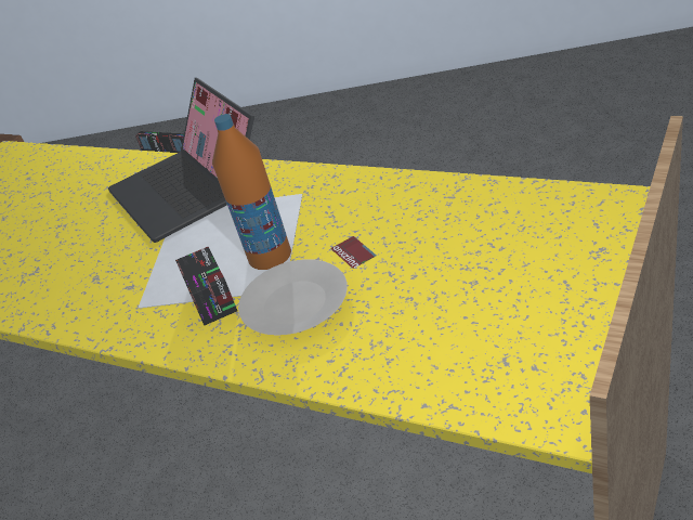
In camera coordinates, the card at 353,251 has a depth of 1.56 m.
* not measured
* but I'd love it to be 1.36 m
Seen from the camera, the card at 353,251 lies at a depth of 1.56 m.
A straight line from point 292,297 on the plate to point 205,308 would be 0.16 m long.
